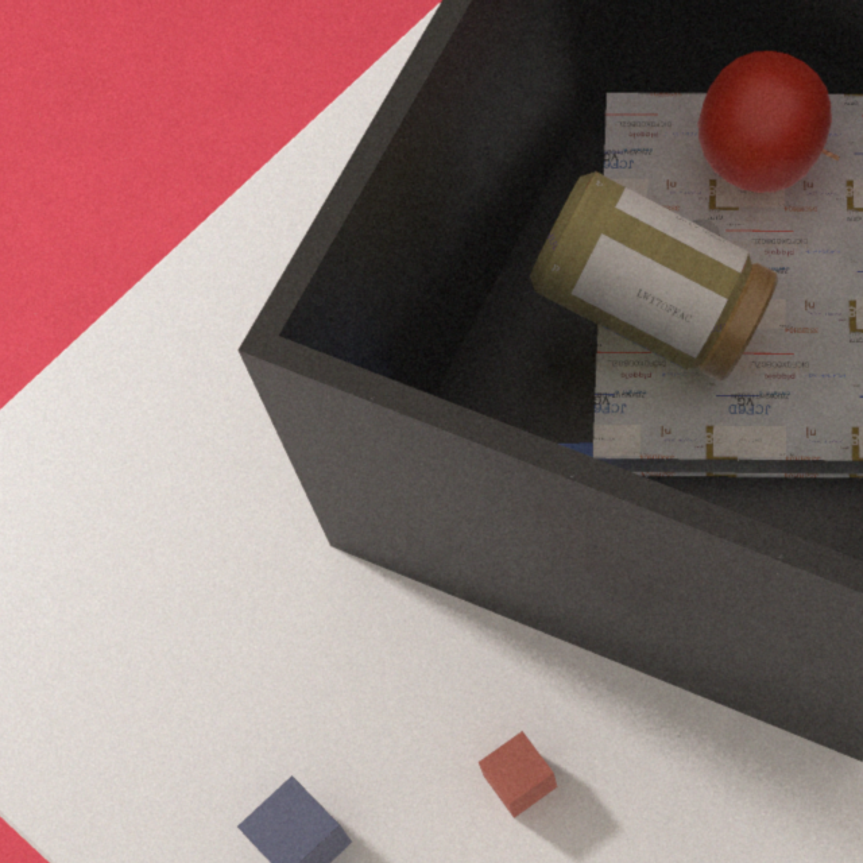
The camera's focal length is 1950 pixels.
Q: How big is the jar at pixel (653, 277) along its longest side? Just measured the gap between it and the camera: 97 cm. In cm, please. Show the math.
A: Depth = 97.0 cm (your figure)
Endpoints: (555, 226), (755, 330)
Size in pixels = √((755 − 555)² + (330 − 226)²) = 225 px
True size = depth × size in pixels / focal length = 97.0 × 225 / 1950 = 11.2 cm
